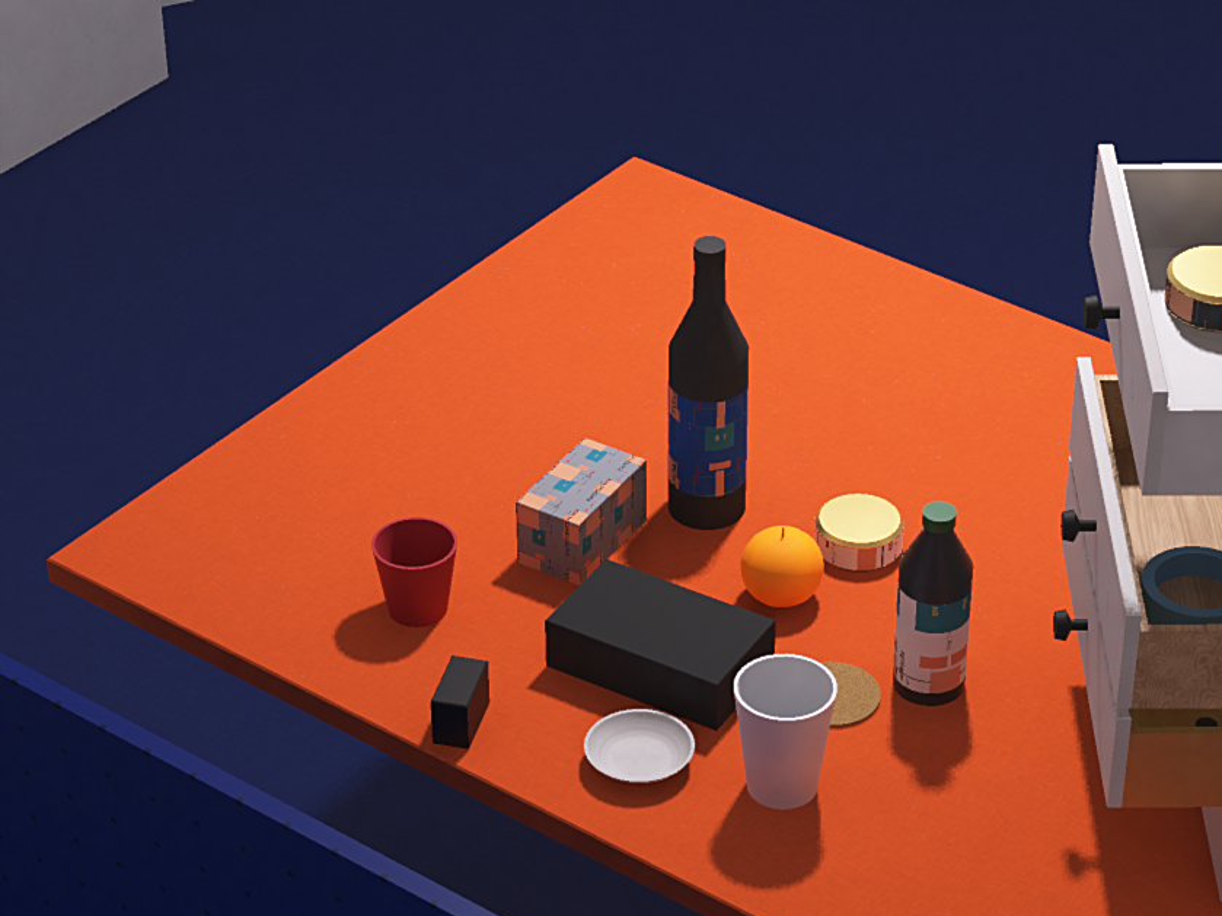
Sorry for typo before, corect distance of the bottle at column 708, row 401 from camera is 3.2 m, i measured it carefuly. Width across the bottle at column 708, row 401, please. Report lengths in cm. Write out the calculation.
Distance = 320.0 cm (your figure)
Endpoints: (669, 383), (747, 383)
Size in the image = 747 - 669 = 78 px
Focal length: about 3410 px
True size = distance * size in the image / focal length = 320.0 * 78 / 3410 = 7.3 cm
